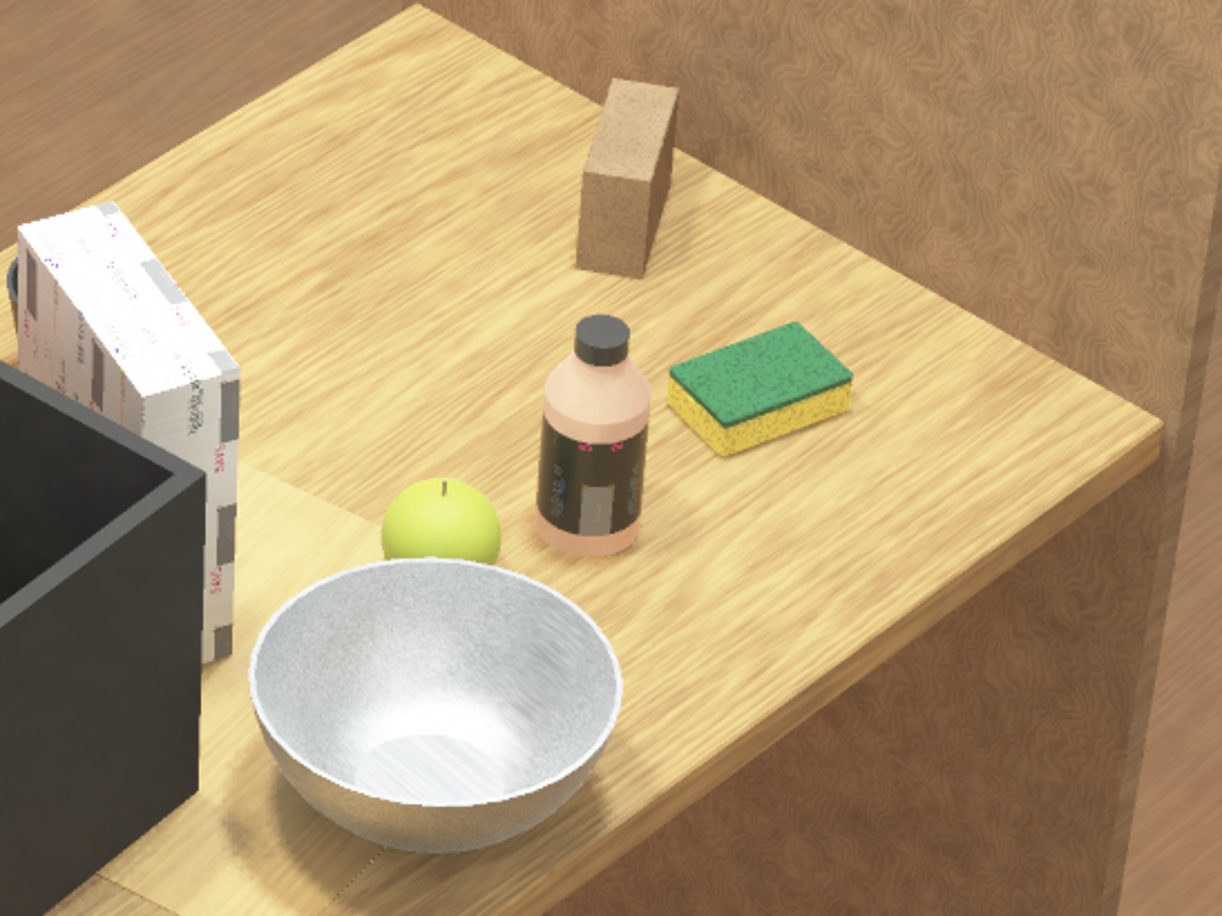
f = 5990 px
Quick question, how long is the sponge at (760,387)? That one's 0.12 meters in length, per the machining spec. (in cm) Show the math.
Physical size = 12.0 cm (your figure)
Answer: 12.0 cm
